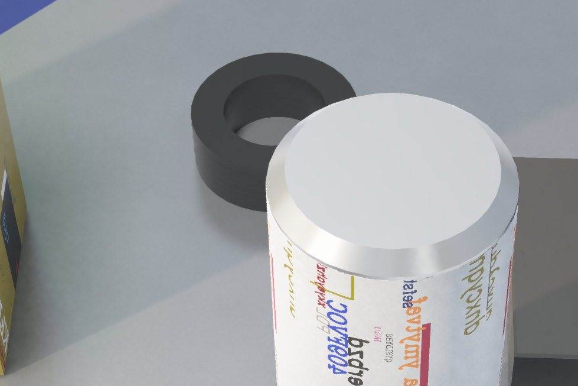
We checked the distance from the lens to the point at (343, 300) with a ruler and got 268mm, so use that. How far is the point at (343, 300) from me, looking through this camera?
268mm
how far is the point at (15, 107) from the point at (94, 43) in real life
about 30mm
